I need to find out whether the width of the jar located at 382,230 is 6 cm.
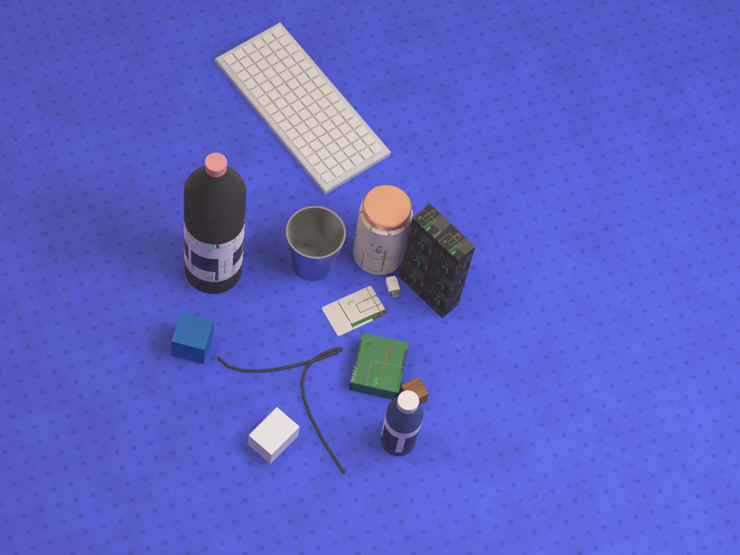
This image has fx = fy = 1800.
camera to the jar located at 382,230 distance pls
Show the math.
Physical size ≈ 7.6 cm
Edge pixels: (357, 224), (408, 234)
Apparent size = √((408 - 357)² + (234 - 224)²) = 52 px
Depth = focal length · physical size / apparent size = 1800 · 7.6 / 52 = 263.1 cm
